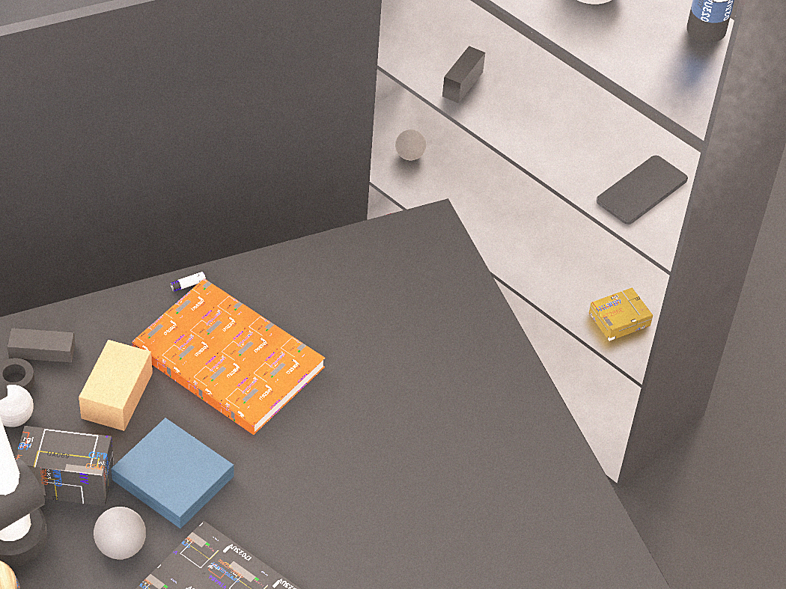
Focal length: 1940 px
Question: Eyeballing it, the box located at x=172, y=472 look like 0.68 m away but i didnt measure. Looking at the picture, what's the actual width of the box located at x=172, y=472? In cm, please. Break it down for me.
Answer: Distance ≈ 254.2 cm
Opposite edges: (135, 445), (210, 499)
Apparent size = √((210 - 135)² + (499 - 445)²) = 92 px
Actual size = distance · apparent size / focal length = 254.2 · 92 / 1940 = 12.1 cm
